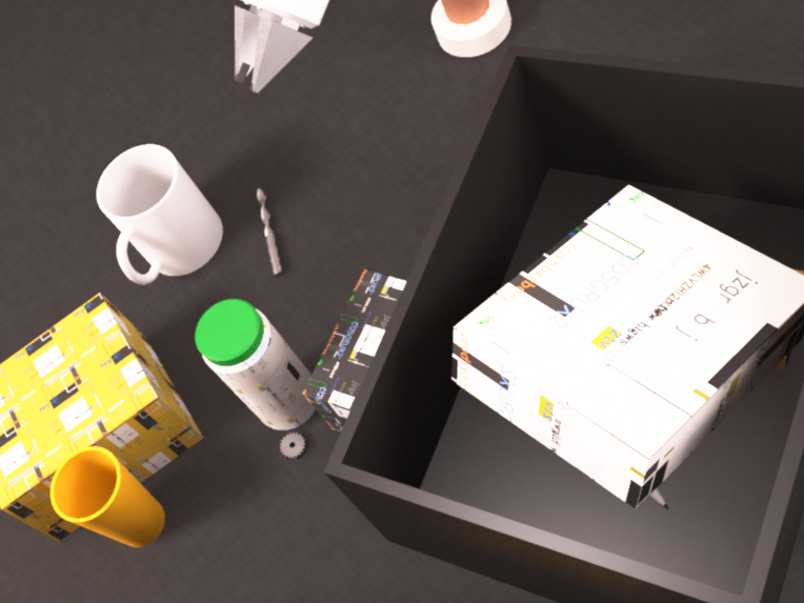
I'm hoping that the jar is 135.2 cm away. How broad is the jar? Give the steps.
Distance from the camera ≈ 95.3 cm
Edge pixels: (232, 388), (283, 340)
Span in the image = √((283 − 232)² + (388 − 340)²) = 70 px
Focal length ≈ 1110 px
Real span = distance from the camera × span in the image / focal length = 95.3 × 70 / 1110 = 6.0 cm
